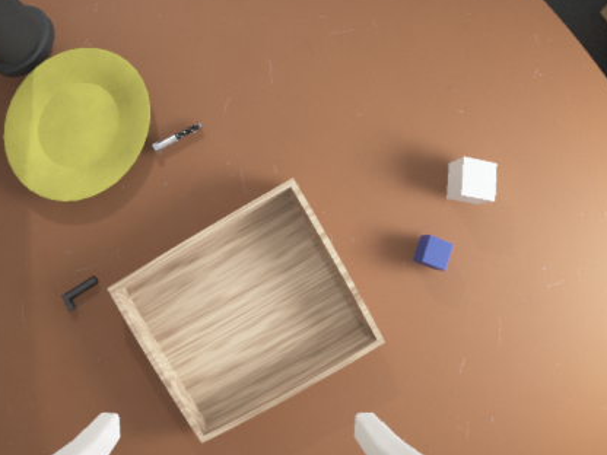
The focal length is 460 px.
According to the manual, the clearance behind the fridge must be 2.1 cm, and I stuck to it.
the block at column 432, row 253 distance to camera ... 44.7 cm.
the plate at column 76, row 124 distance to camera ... 44 cm.
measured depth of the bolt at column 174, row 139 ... 44.4 cm.
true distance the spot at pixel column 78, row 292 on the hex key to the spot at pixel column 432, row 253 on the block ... 36.6 cm.
